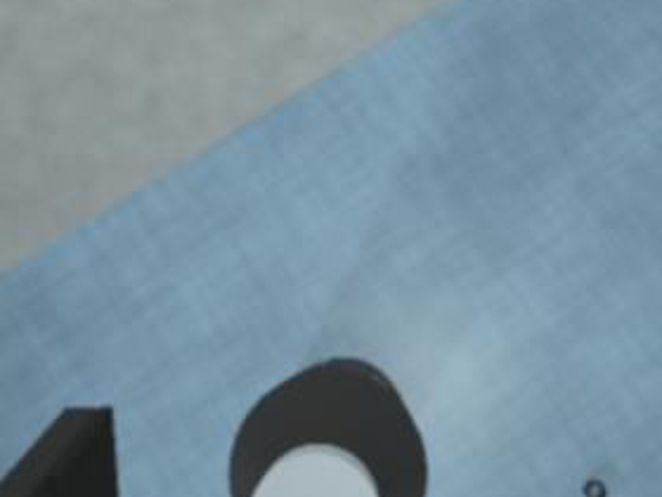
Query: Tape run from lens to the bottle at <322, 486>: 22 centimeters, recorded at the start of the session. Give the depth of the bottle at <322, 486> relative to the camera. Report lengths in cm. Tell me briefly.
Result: The depth is 22 centimeters.
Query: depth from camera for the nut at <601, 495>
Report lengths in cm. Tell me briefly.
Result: 45.5 centimeters.
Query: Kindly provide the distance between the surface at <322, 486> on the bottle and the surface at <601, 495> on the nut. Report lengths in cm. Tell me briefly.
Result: It comes to 30.6 centimeters.
